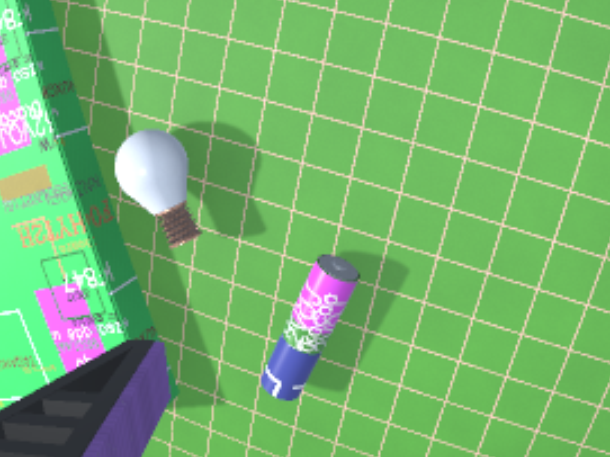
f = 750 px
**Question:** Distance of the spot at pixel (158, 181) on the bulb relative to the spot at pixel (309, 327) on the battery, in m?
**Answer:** 0.064

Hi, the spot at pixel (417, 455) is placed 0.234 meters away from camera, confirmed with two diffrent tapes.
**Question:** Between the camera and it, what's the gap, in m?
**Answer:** 0.234

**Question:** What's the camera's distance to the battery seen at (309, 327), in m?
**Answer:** 0.217

